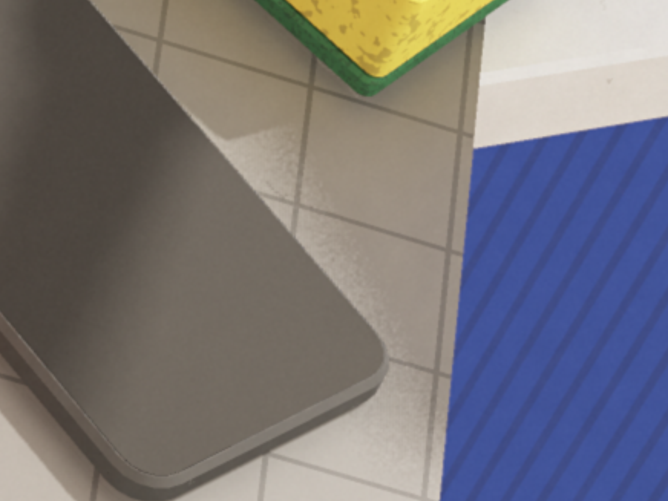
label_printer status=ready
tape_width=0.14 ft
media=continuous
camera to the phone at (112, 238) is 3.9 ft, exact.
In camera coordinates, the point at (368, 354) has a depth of 3.9 ft.
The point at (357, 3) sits 4 ft from the camera.
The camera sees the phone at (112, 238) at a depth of 3.9 ft.
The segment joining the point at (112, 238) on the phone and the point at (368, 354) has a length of 0.2 ft.
